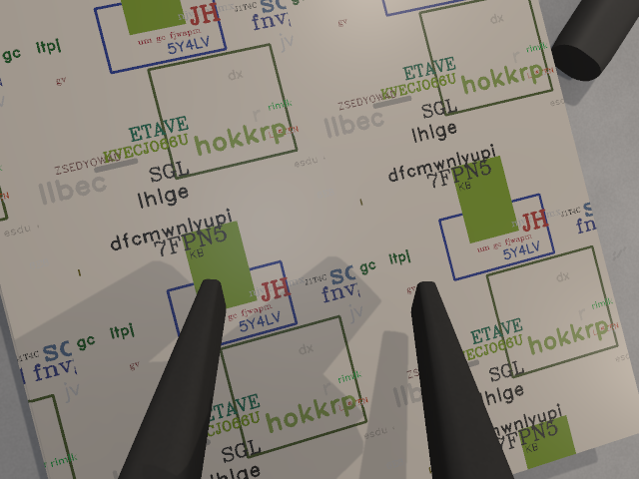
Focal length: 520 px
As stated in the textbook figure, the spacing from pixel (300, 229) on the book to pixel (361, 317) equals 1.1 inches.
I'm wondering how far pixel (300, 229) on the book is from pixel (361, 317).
1.1 inches
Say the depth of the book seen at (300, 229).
5.2 inches
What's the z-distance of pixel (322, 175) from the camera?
5.3 inches
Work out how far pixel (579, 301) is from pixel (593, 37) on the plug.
3 inches
